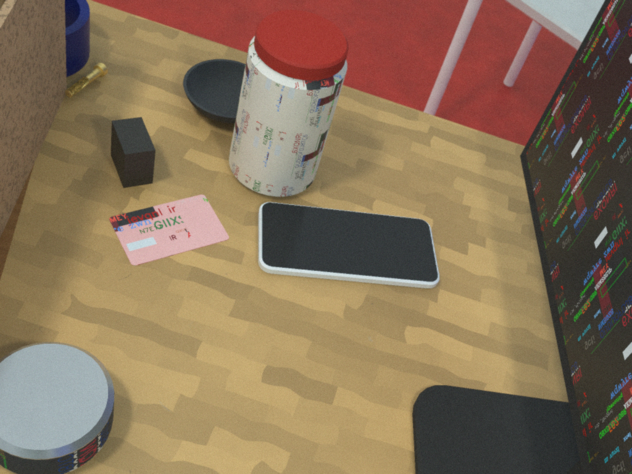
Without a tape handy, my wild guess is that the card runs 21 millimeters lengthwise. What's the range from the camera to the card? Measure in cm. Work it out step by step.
Actual size ≈ 8.5 cm
Opposite edges: (120, 242), (216, 215)
Size in pixels = √((216 - 120)² + (242 - 215)²) = 100 px
Focal length ≈ 820 px
Distance from the camera = focal length · actual size / size in pixels = 820 · 8.5 / 100 = 69.7 cm
